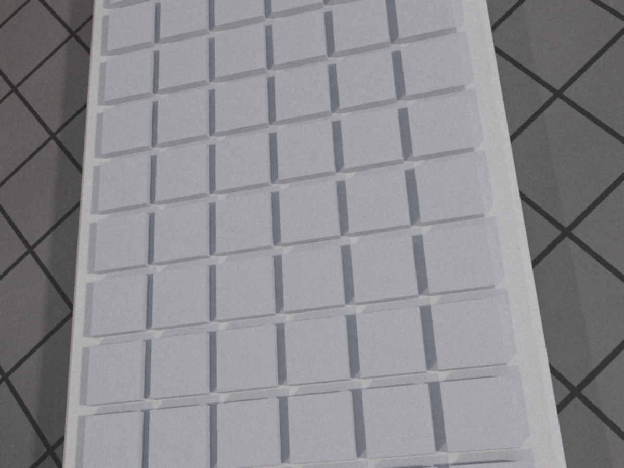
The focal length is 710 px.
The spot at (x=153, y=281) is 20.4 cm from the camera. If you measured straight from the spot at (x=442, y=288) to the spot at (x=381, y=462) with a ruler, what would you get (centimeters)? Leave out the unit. 4.4
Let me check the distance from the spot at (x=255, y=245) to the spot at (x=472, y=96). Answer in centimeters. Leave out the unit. 7.2
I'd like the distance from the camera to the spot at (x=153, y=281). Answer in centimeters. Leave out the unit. 20.4
